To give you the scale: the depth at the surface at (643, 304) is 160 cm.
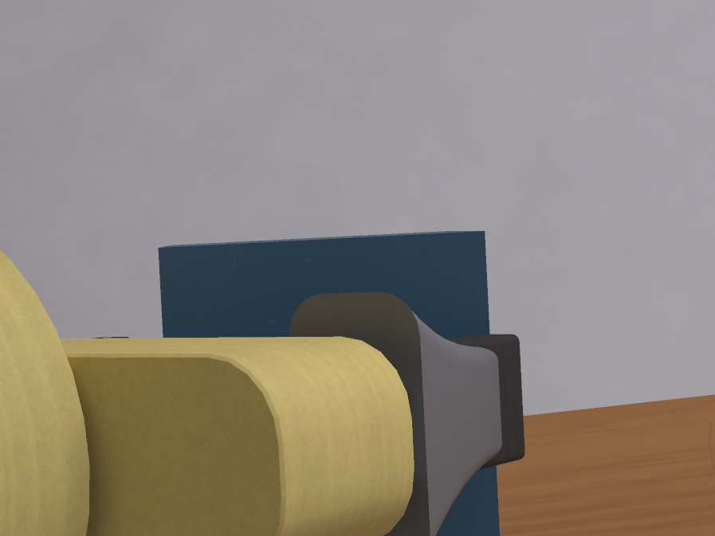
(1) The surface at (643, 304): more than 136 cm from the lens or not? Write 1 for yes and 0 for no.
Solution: 1
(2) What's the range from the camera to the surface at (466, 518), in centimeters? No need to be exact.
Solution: approximately 41 cm
